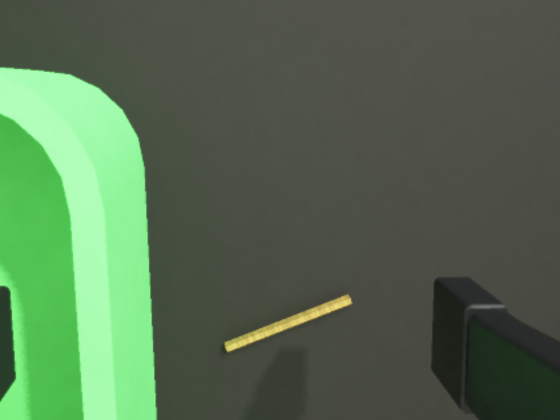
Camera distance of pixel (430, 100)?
21.8 cm
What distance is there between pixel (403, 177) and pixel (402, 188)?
0.4 cm
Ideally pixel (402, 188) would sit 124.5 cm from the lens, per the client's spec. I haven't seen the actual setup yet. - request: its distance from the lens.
22.3 cm
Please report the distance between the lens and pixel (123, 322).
16 cm
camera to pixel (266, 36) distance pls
20.8 cm
